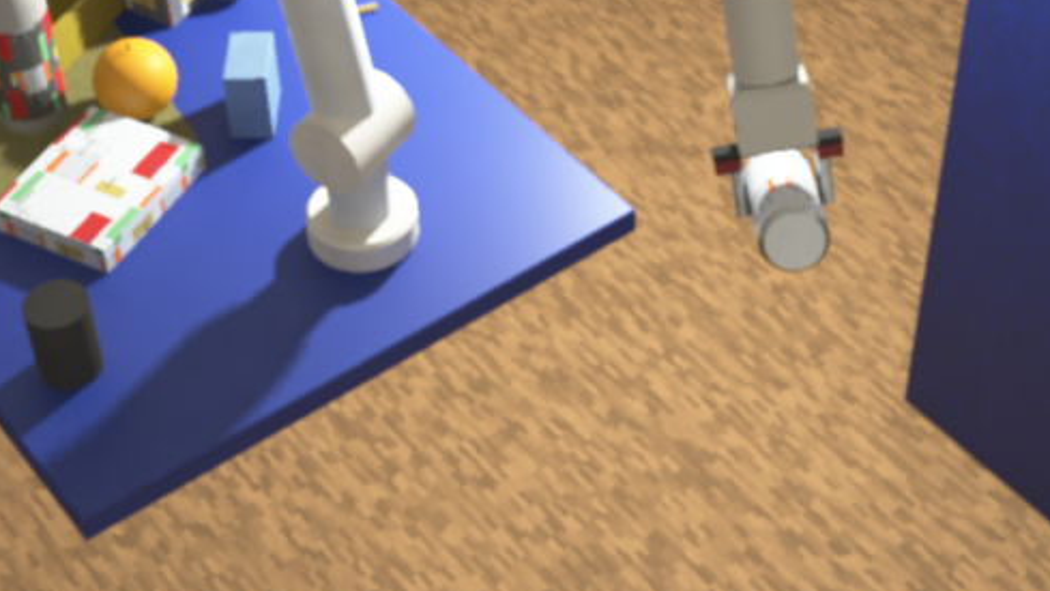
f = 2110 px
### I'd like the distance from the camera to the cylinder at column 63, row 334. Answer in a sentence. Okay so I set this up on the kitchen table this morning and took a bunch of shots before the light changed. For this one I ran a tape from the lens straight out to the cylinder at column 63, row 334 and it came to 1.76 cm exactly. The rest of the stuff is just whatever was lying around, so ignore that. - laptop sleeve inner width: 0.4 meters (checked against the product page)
Roughly 1.76 meters. The 1.76 cm figure must have the wrong number or unit.

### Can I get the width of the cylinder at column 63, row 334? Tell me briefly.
0.05 meters wide.

